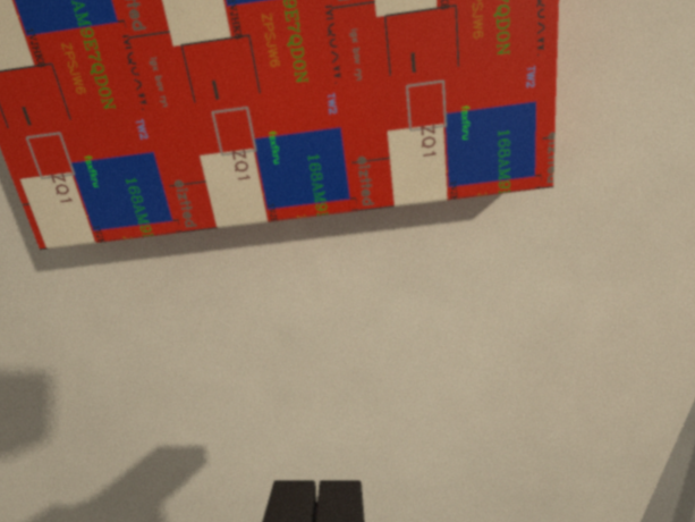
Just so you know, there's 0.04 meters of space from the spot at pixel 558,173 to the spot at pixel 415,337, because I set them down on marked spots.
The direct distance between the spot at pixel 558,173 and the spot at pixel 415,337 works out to 0.04 meters.
